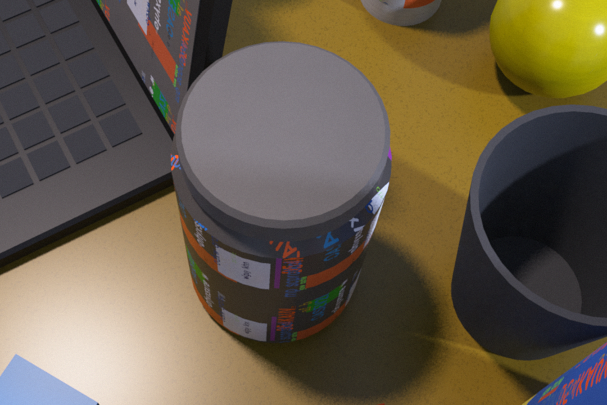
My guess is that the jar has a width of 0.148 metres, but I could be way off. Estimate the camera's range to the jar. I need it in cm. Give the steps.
True span ≈ 7.3 cm
Endpoints: (176, 196), (387, 187)
Span in pixels = √((387 - 176)² + (196 - 187)²) = 211 px
Focal length ≈ 860 px
Distance from the camera = focal length × true span / span in pixels = 860 × 7.3 / 211 = 29.8 cm
